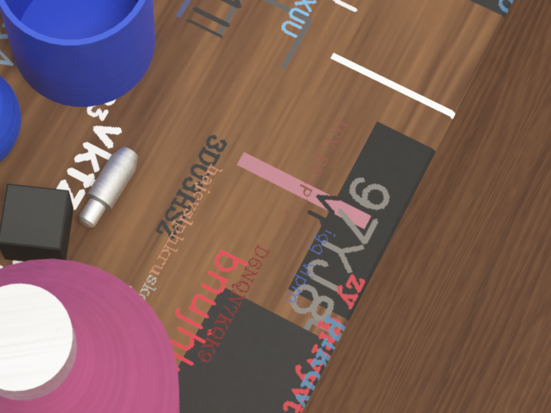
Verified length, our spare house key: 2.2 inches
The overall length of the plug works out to 1.8 inches.
